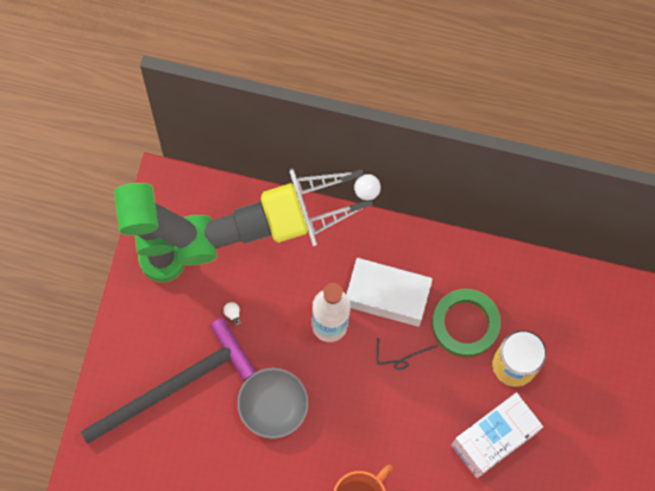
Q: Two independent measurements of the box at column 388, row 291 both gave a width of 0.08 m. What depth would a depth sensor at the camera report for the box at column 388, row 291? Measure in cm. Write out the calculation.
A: True size ≈ 8.0 cm (given)
Endpoints: (381, 315), (394, 269)
Size in the image = √((394 - 381)² + (315 - 269)²) = 48 px
Focal length ≈ 1540 px
Depth = focal length · true size / size in the image = 1540 · 8.0 / 48 = 256.7 cm
